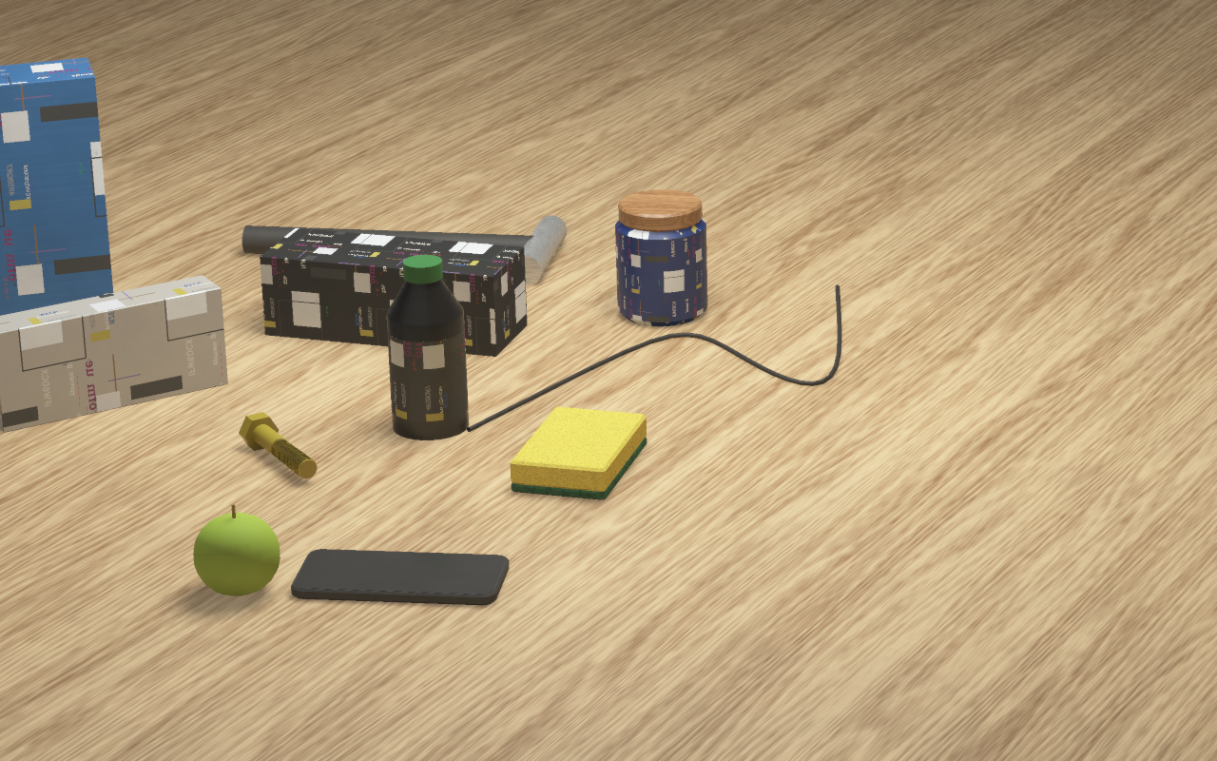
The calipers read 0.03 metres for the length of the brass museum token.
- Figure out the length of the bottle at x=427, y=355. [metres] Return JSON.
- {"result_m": 0.14}
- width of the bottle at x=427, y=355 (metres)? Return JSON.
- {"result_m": 0.06}
